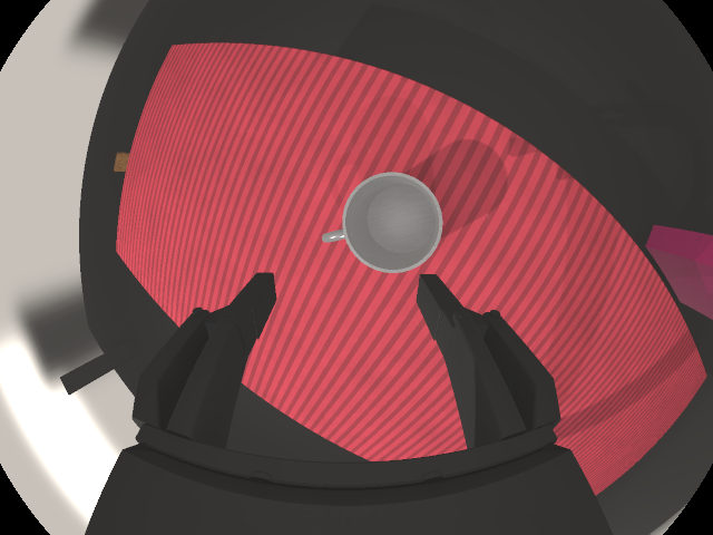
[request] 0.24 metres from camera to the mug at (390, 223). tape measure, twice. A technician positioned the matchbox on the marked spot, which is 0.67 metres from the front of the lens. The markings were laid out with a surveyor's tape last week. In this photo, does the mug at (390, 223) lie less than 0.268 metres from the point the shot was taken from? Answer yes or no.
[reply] Yes.
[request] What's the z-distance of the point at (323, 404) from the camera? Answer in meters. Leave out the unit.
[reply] 0.32
